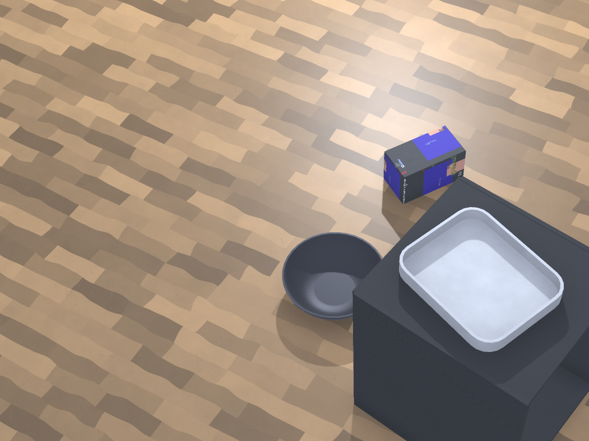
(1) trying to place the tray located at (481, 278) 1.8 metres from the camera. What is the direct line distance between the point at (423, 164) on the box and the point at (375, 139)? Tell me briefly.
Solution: Looks like 0.17 metres.
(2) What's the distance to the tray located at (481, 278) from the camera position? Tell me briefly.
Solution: I'd estimate 1.51 metres.
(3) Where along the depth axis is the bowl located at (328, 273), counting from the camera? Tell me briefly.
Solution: Looks like 1.9 metres.
